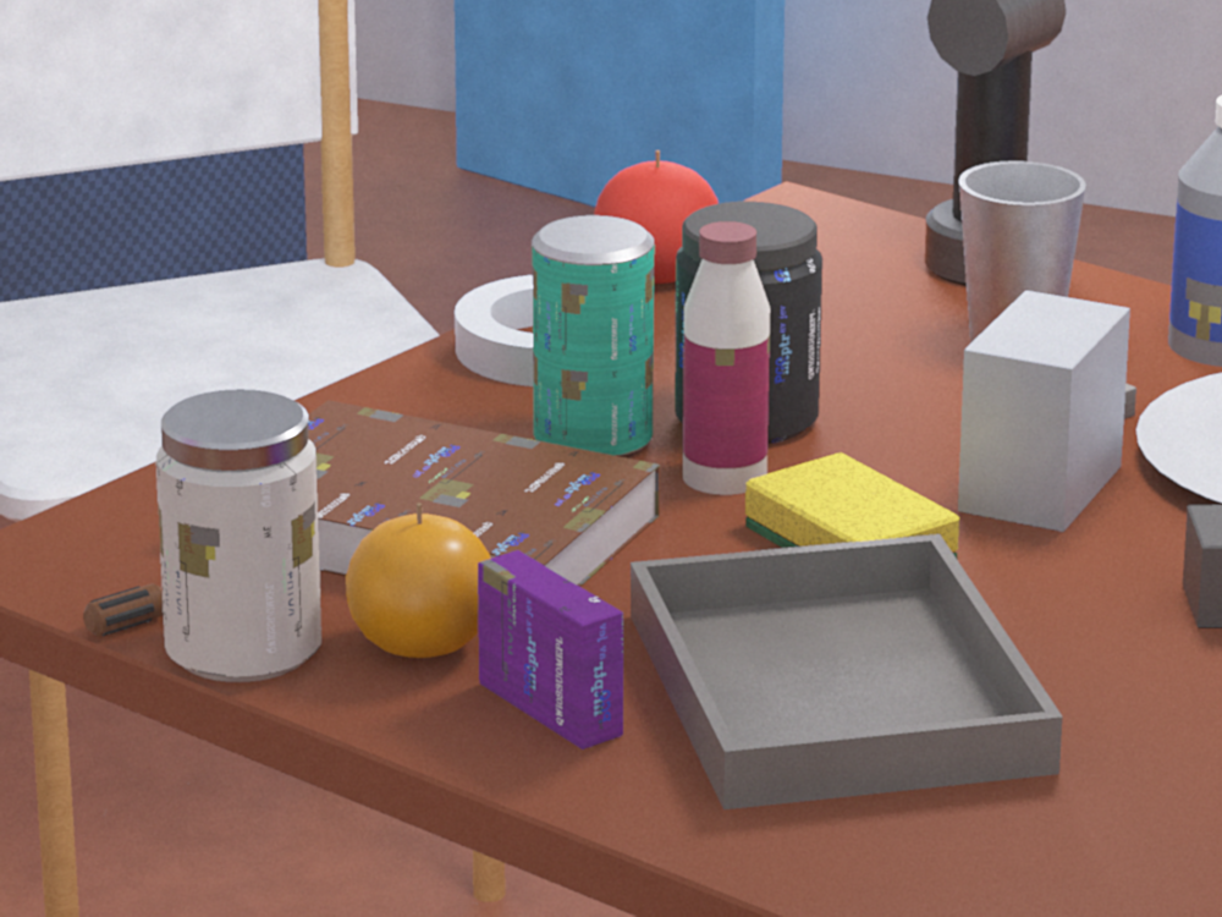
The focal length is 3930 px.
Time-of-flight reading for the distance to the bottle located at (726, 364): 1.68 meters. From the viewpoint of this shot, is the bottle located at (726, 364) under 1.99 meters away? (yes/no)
yes
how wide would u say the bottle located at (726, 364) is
0.04 meters
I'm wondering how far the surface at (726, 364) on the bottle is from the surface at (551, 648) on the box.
0.23 meters
